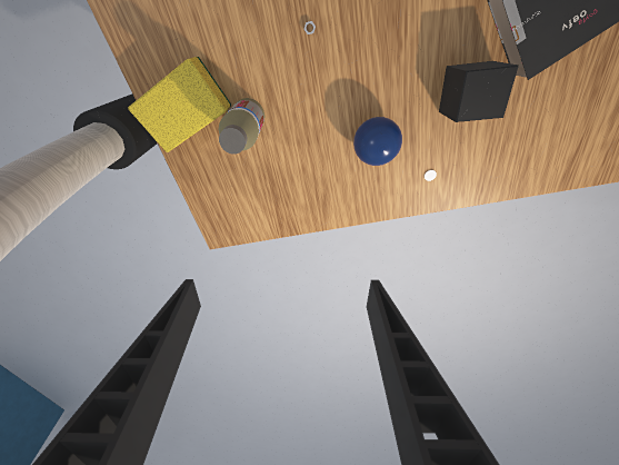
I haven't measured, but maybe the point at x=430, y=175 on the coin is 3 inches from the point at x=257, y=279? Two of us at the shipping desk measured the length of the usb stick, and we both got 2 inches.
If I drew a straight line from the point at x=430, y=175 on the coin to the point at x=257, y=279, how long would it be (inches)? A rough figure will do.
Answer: 48 inches
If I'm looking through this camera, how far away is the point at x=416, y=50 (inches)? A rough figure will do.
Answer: 15 inches
